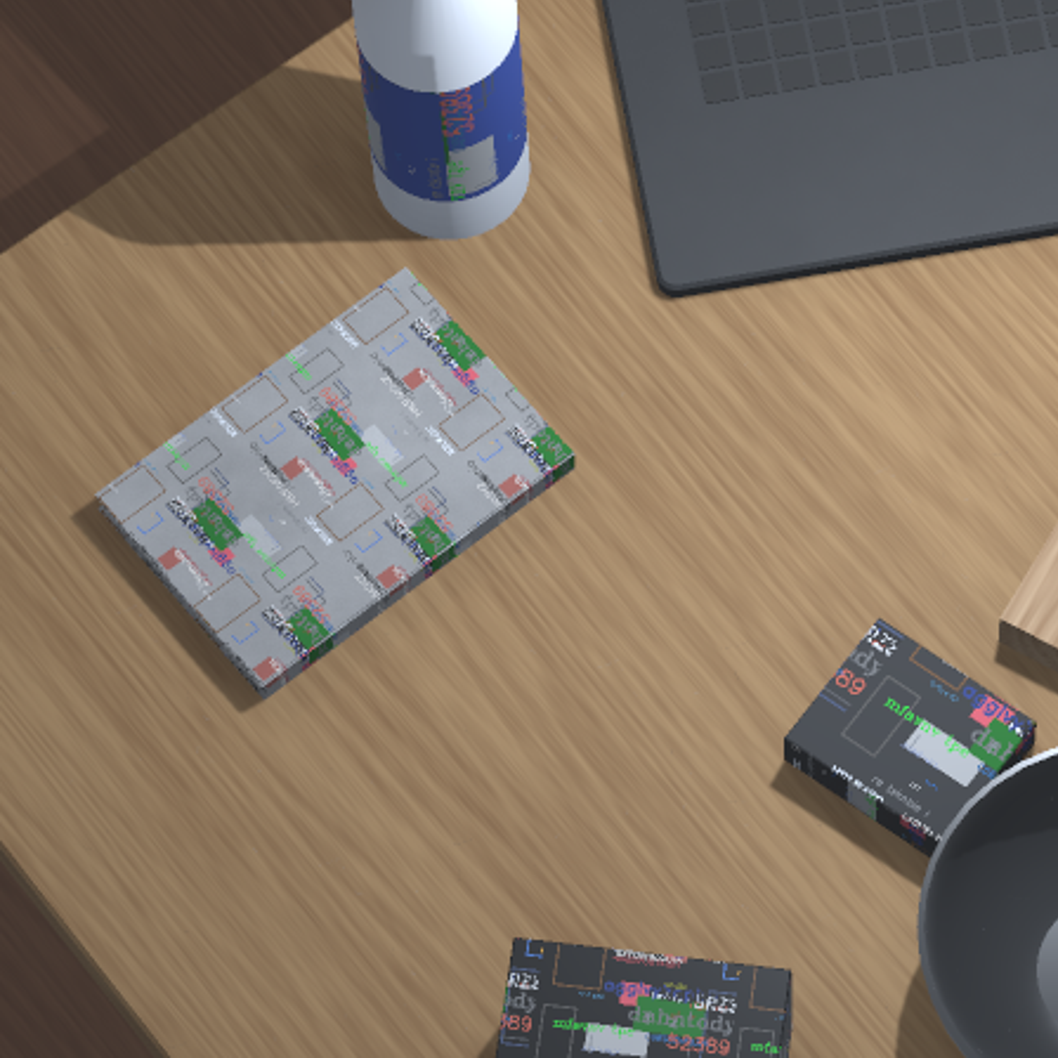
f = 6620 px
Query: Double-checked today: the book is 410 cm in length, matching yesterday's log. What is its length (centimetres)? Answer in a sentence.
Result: It looks closer to 19 cm, so I'd double-check that 410 cm.
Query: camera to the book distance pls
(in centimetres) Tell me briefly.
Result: Looks like 313 cm.
